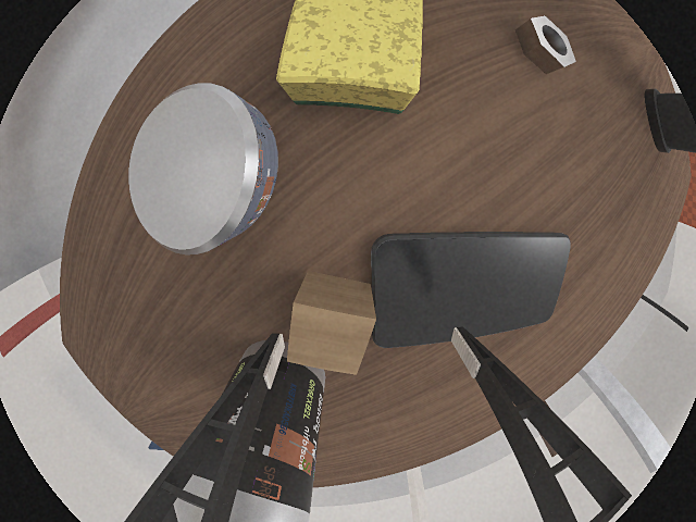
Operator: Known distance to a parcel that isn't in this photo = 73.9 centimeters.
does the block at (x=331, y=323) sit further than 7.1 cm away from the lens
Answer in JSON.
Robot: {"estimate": true}
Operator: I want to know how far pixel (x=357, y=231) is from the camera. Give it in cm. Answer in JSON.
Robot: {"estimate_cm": 12.4}
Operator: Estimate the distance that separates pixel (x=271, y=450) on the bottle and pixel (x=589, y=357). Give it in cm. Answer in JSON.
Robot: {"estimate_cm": 37.7}
